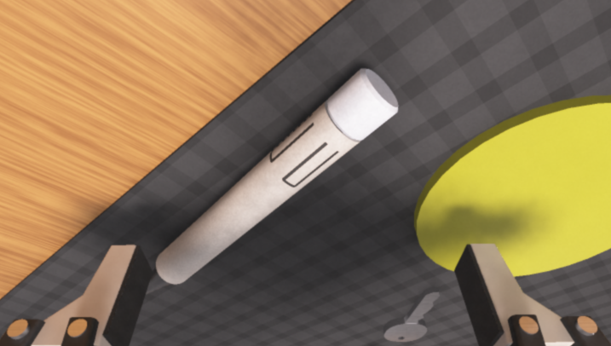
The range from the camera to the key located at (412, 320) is 201 mm.
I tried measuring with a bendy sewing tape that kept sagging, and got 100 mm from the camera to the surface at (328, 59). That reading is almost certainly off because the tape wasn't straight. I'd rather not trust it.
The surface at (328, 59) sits 101 mm from the camera.
